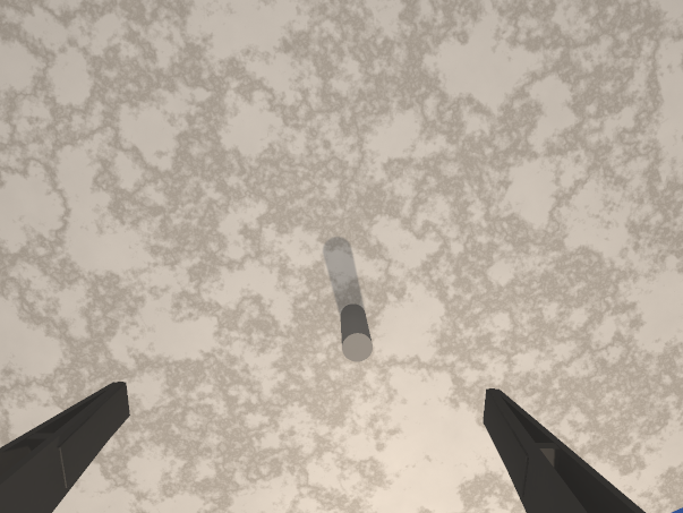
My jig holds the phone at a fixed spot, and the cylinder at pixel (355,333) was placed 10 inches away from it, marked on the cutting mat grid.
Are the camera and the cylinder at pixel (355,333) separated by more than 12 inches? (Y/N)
N

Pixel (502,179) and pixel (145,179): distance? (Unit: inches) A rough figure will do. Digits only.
10

